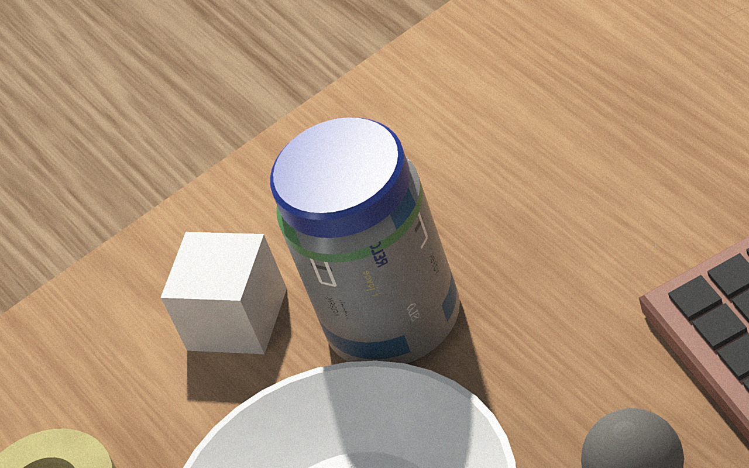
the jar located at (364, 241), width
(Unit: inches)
That'd be about 2.3 in.

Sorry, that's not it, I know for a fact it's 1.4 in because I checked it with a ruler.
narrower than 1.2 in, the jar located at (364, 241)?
nope

